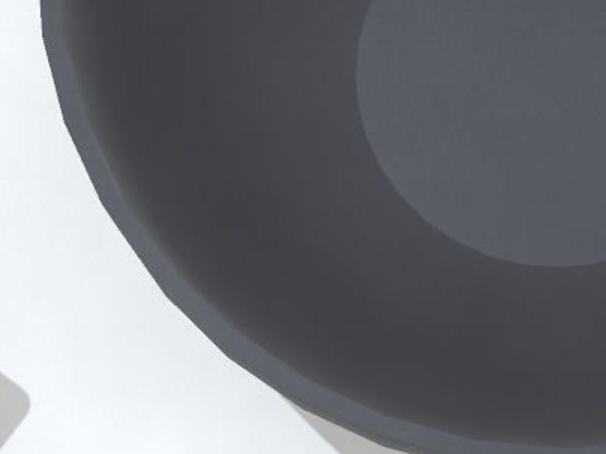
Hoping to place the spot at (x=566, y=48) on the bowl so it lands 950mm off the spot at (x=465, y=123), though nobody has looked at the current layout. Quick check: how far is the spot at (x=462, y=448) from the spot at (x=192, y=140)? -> 86mm.
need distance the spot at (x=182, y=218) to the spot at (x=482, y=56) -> 64mm.
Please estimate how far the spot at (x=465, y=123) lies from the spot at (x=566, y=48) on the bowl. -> 20mm.
